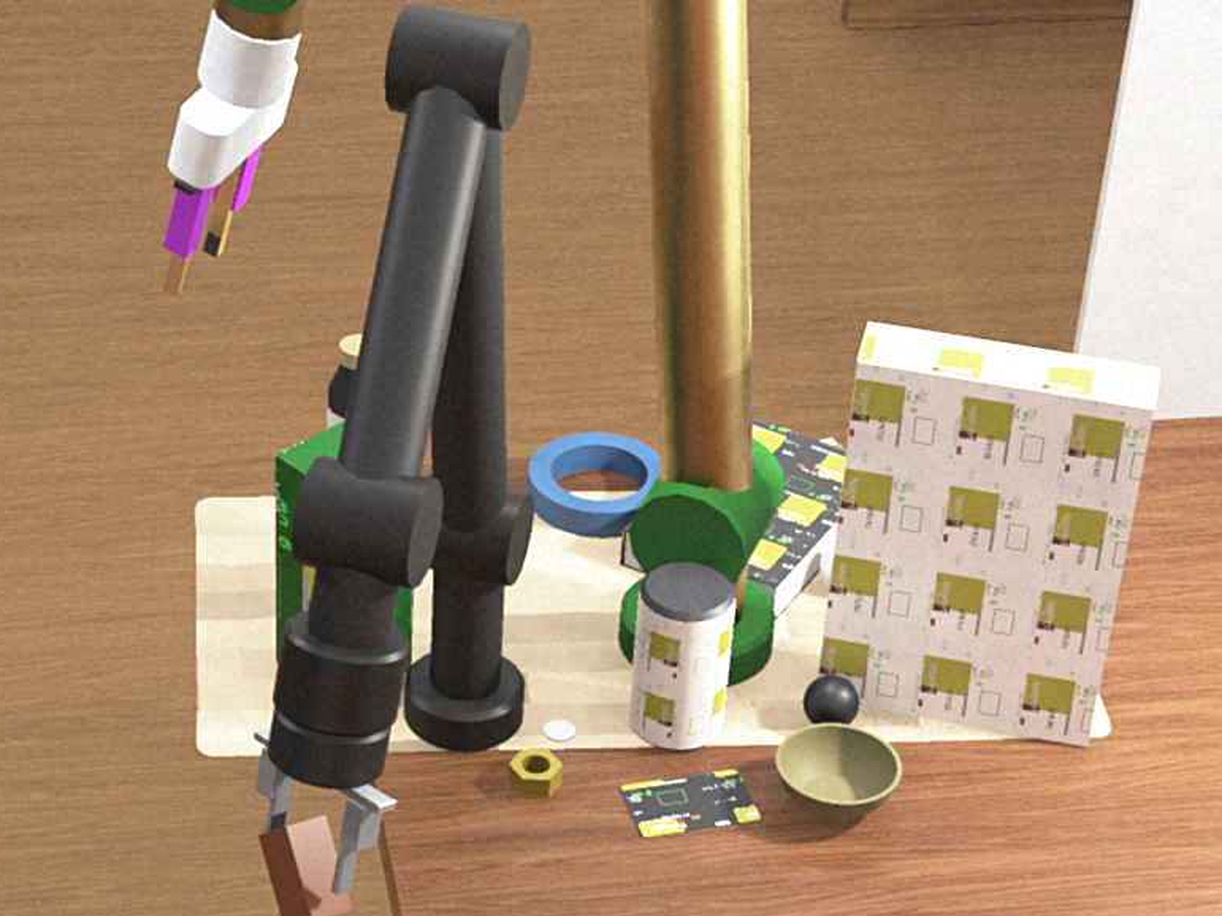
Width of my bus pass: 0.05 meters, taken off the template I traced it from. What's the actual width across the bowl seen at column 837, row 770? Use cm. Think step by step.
Distance ≈ 214.9 cm
Edges: (777, 771), (901, 771)
Apparent size = 901 - 777 = 124 px
Focal length ≈ 3120 px
Actual size = distance · apparent size / focal length = 214.9 · 124 / 3120 = 8.5 cm
